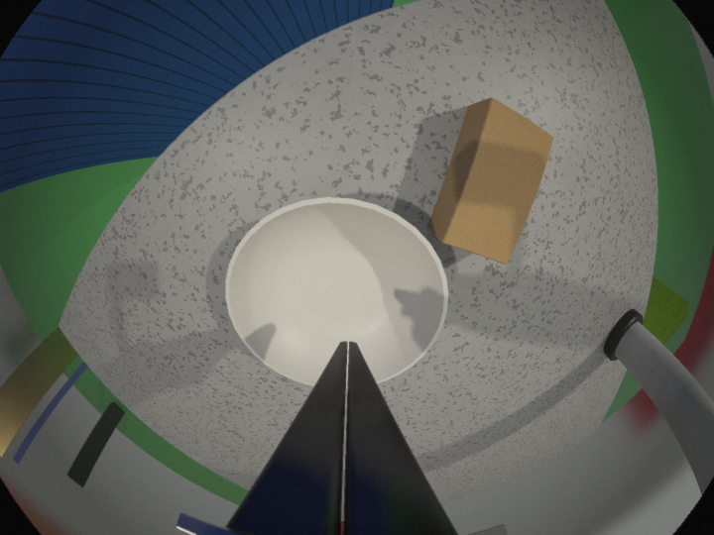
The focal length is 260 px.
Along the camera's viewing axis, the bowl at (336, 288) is 198 millimetres out.
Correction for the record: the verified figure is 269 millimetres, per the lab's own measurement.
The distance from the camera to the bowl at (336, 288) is 269 millimetres.
